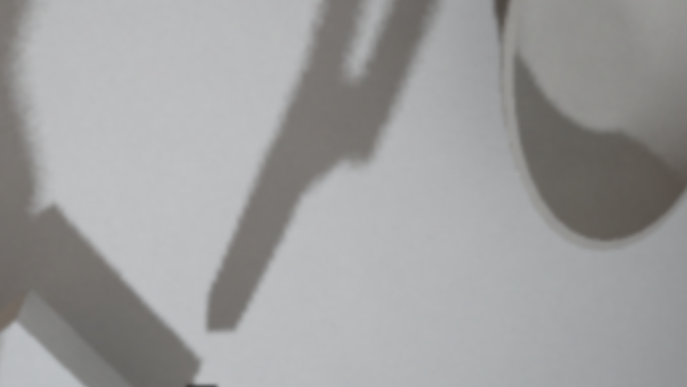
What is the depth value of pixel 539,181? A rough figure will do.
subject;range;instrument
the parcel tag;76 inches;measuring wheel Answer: It's 6 inches away.
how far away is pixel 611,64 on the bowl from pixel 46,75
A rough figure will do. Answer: The distance is about 7 inches.
